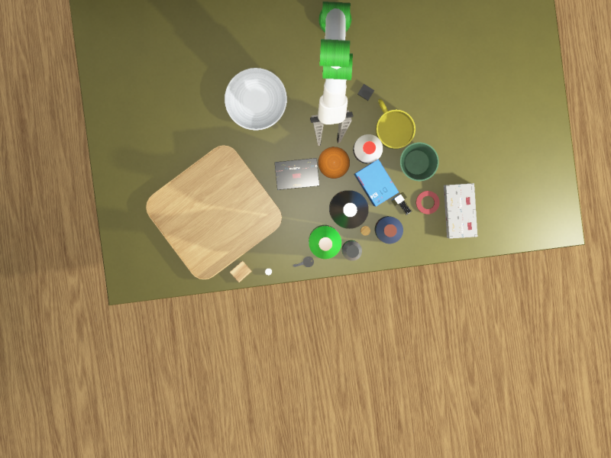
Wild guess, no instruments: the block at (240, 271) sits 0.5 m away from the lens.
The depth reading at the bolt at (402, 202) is 4.5 m.
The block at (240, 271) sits 4.5 m from the camera.
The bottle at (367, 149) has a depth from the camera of 4.3 m.
